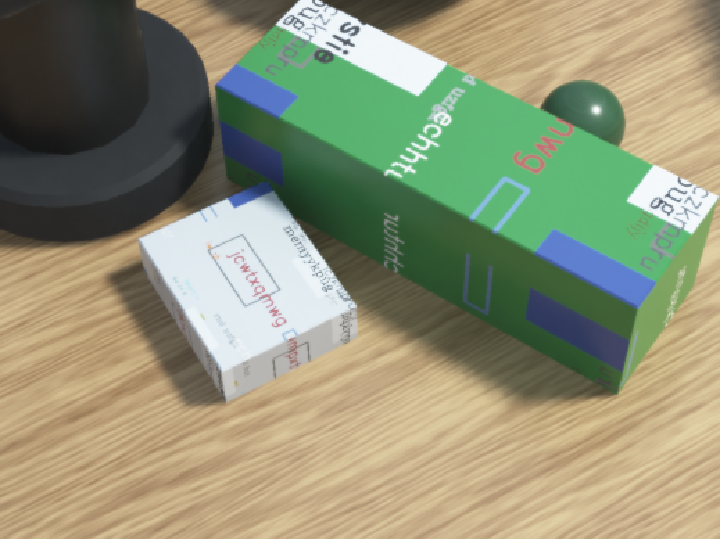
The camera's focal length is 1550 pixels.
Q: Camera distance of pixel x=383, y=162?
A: 682 millimetres.
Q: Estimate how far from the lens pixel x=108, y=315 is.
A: 721 millimetres.
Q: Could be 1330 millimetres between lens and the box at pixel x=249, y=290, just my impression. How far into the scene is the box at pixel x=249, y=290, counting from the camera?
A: 695 millimetres.
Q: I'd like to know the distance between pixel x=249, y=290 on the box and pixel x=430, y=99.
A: 119 millimetres.
